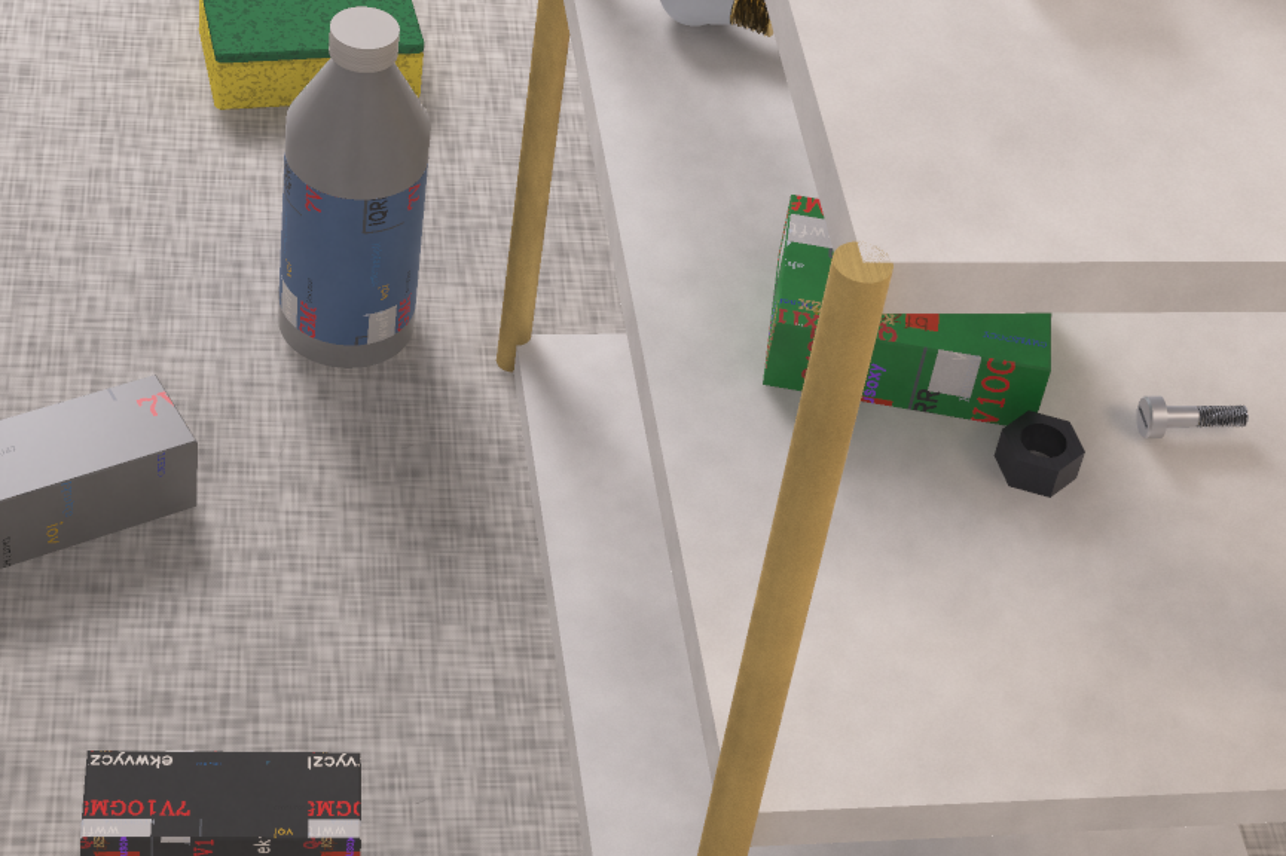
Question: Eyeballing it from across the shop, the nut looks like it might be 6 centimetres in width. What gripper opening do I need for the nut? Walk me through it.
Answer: Depth ≈ 94.2 cm
Edges: (997, 442), (1079, 465)
Span in the image = √((1079 - 997)² + (465 - 442)²) = 85 px
Focal length ≈ 2740 px
Real span = depth · span in the image / focal length = 94.2 · 85 / 2740 = 2.9 cm
